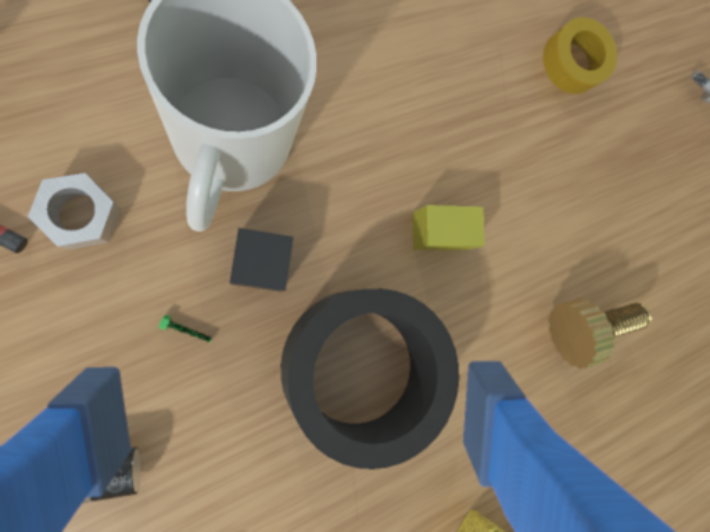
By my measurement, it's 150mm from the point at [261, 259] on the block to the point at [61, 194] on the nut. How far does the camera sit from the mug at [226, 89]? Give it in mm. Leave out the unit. 389
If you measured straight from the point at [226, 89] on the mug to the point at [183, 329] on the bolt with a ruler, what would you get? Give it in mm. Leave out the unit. 195
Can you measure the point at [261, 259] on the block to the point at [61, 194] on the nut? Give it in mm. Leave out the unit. 150
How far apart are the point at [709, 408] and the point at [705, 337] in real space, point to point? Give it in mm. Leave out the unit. 72
